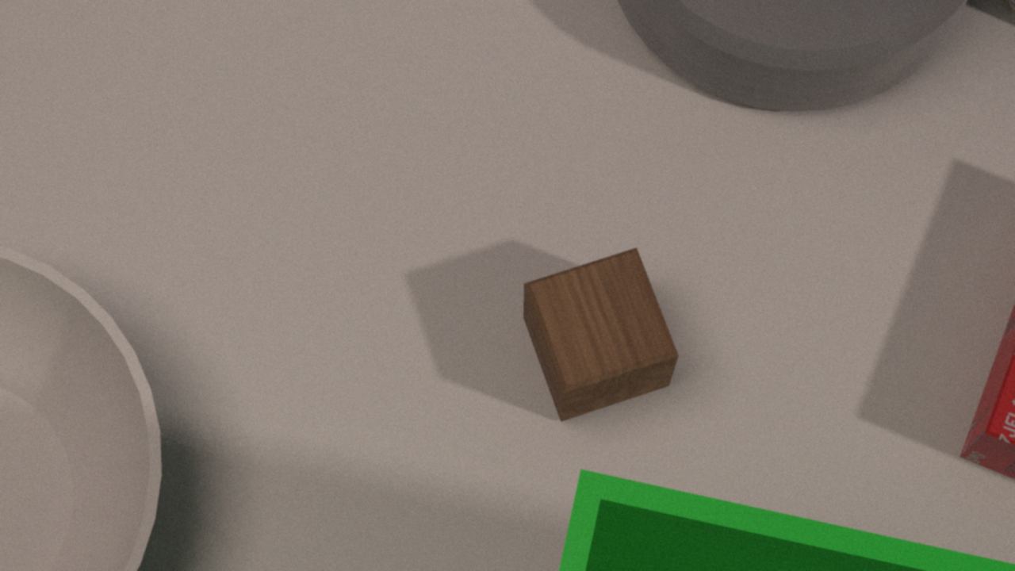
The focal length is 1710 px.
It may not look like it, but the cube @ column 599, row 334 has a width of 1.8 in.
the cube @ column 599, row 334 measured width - 1.8 in
